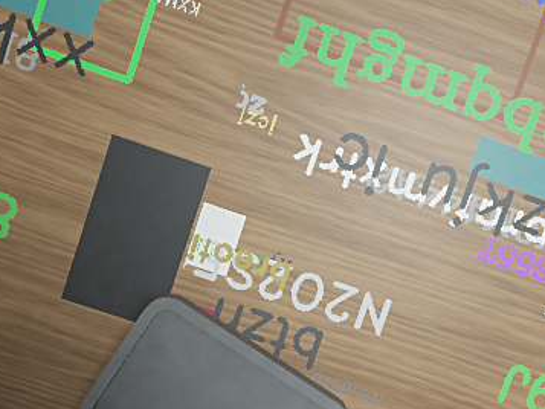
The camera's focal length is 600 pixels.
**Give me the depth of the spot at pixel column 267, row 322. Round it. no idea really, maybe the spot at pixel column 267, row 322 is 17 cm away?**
37 cm

